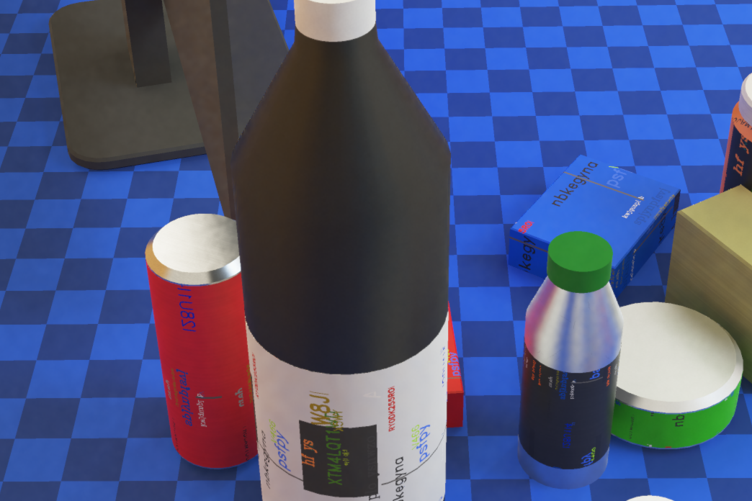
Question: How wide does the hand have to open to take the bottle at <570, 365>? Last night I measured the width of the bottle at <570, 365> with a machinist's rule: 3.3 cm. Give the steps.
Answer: Real size = 3.3 cm (given)
Answer: 3.3 cm
